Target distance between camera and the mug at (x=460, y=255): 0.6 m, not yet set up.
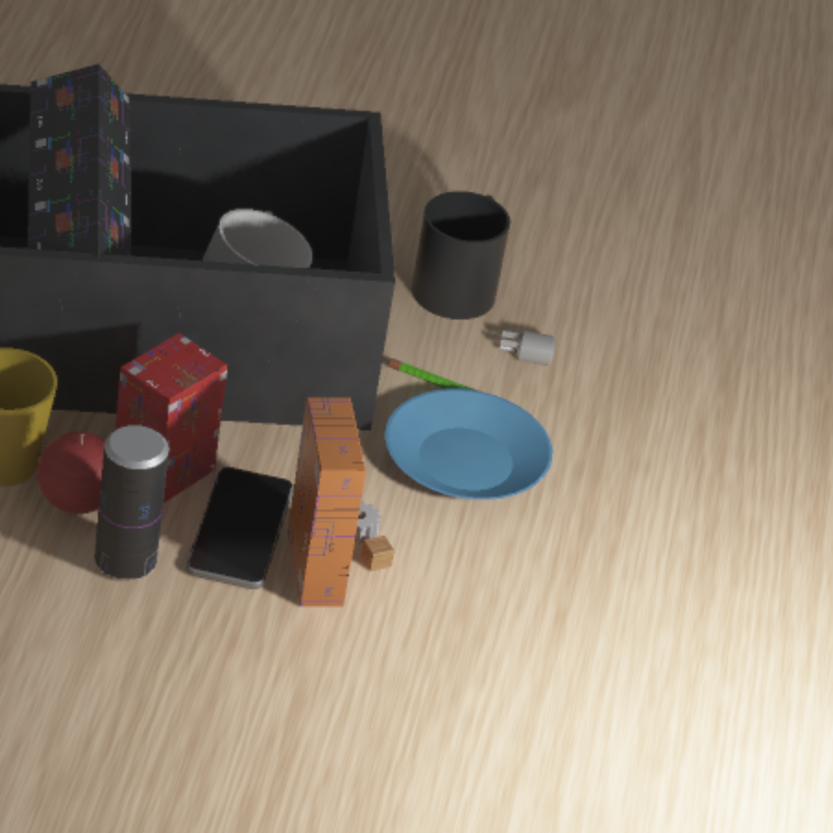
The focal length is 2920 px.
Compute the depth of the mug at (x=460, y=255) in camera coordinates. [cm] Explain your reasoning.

Real size ≈ 12.3 cm
Edges: (450, 318), (471, 192)
Size in the image = √((471 − 450)² + (318 − 192)²) = 128 px
Depth = focal length × real size / size in the image = 2920 × 12.3 / 128 = 280.6 cm
